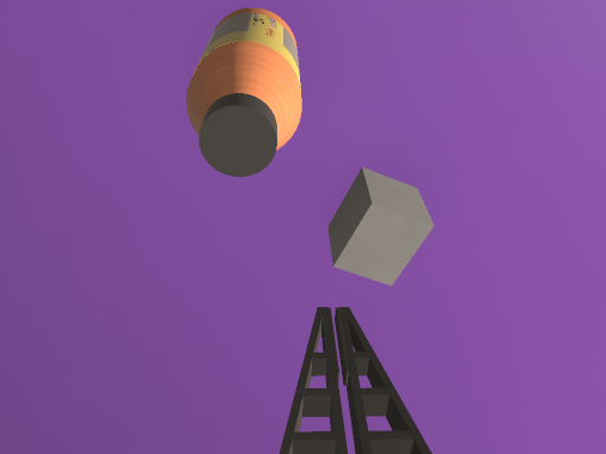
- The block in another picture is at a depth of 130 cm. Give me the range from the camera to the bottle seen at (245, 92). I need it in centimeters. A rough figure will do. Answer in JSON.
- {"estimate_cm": 19}
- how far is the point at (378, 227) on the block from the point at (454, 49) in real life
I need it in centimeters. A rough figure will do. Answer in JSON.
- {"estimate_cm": 11}
